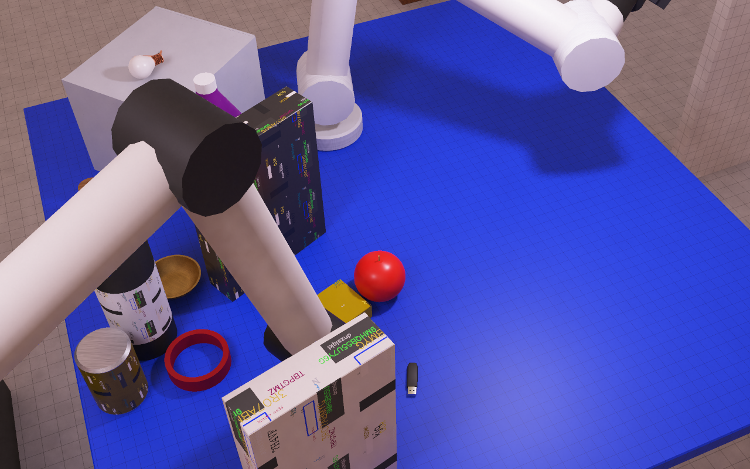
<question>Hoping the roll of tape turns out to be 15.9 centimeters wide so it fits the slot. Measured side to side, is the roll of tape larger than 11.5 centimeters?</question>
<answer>no</answer>
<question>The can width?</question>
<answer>7.1 centimeters</answer>
